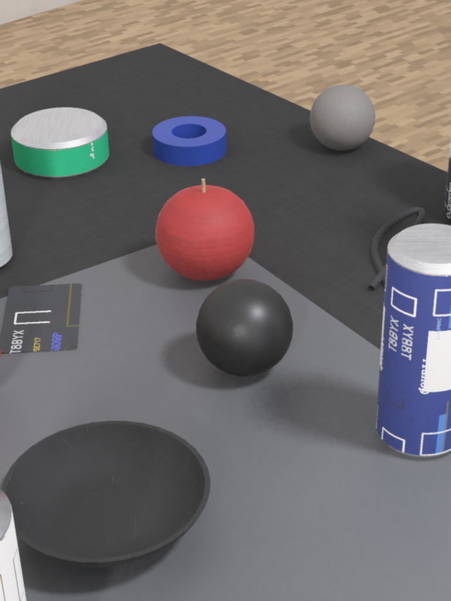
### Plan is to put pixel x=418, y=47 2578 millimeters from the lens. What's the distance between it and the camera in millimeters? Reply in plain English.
Relative to the camera, pixel x=418, y=47 sits at a depth of 3057 millimeters.

